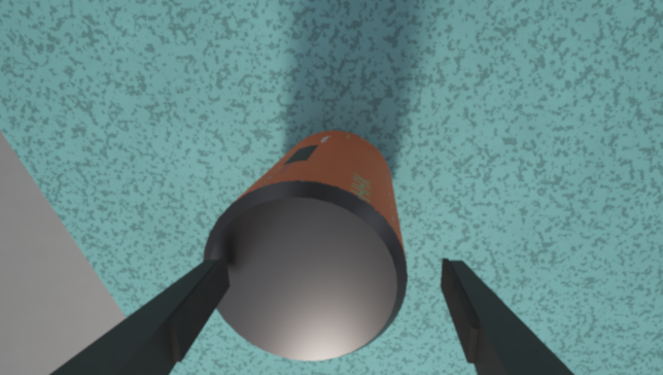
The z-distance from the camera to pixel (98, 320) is 48.6 inches.
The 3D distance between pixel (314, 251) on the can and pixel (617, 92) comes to 8.1 inches.
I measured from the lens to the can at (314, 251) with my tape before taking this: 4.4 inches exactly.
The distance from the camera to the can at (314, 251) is 4.4 inches.
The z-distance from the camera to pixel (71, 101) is 8.8 inches.
